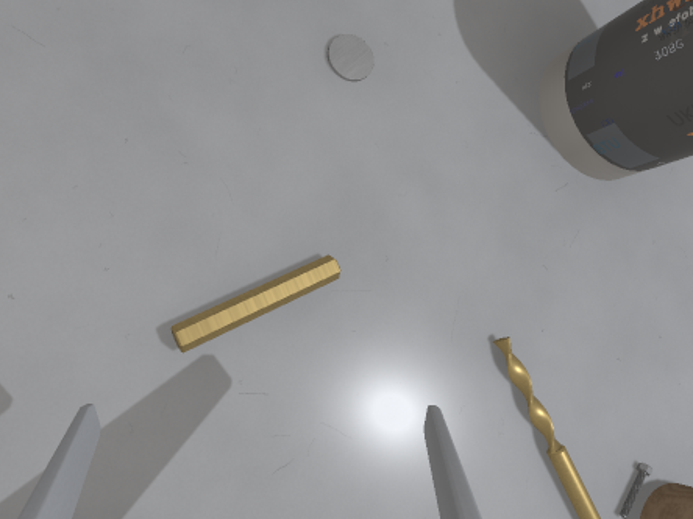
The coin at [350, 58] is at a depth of 21 cm.
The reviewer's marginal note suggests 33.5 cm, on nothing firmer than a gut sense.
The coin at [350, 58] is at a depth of 21 cm.
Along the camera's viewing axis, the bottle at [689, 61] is 18.8 cm out.
